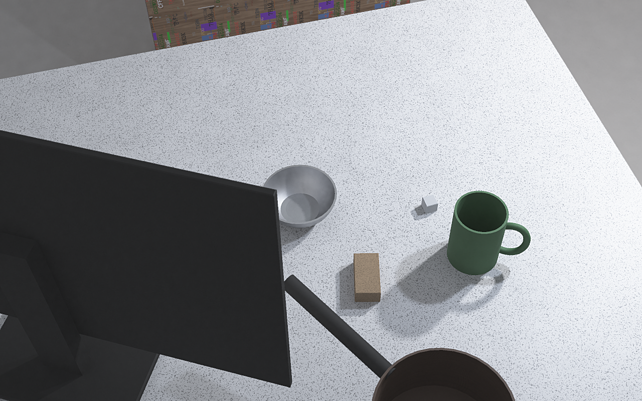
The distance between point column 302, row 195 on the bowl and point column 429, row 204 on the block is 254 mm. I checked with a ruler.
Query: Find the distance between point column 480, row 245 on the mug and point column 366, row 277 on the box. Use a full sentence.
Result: The vector from point column 480, row 245 on the mug to point column 366, row 277 on the box has a length of 214 mm.
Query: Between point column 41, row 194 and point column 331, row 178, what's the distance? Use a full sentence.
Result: The 3D distance between point column 41, row 194 and point column 331, row 178 comes to 697 mm.
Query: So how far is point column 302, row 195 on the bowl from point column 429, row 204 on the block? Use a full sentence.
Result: A straight line from point column 302, row 195 on the bowl to point column 429, row 204 on the block would be 254 mm long.
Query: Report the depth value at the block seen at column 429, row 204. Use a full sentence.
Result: The z-distance from the camera to the block seen at column 429, row 204 is 1748 mm.
